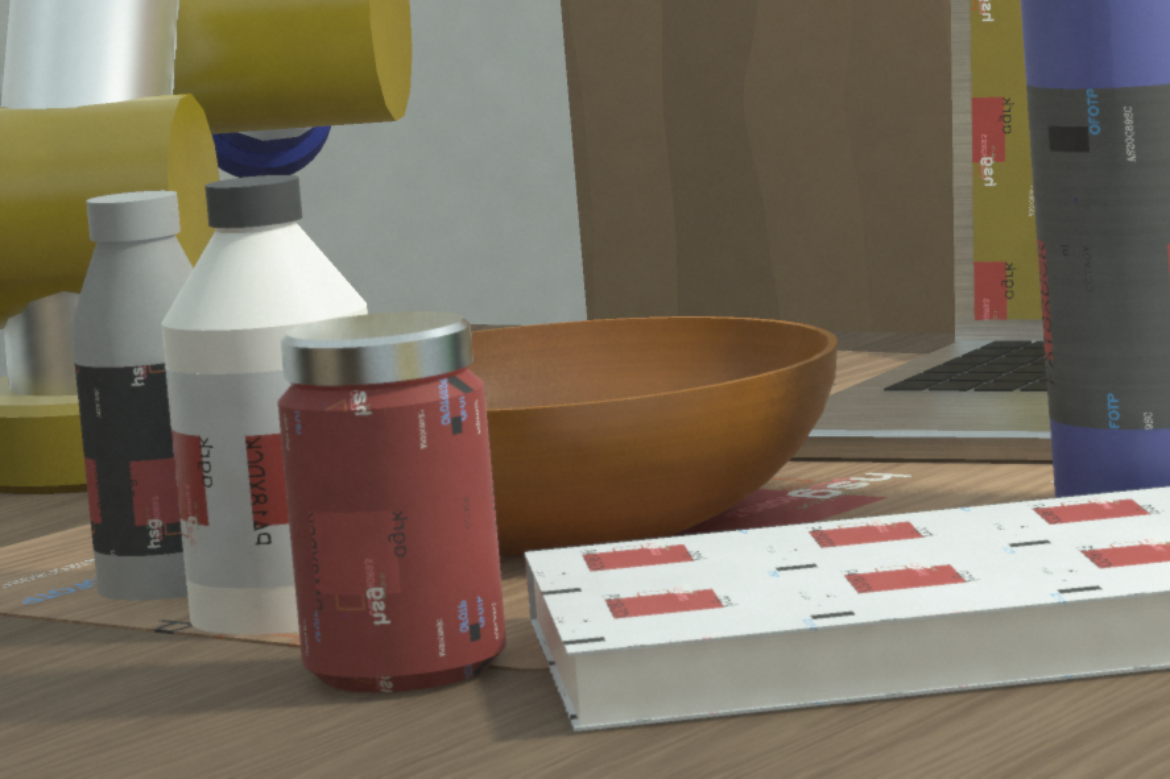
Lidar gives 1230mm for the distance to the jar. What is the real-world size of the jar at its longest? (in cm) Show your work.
Depth = 123.0 cm (your figure)
Edge pixels: (373, 313), (408, 690)
Span in the image = √((408 - 373)² + (690 - 313)²) = 379 px
Focal length ≈ 4170 px
Physical span = depth × span in the image / focal length = 123.0 × 379 / 4170 = 11.2 cm
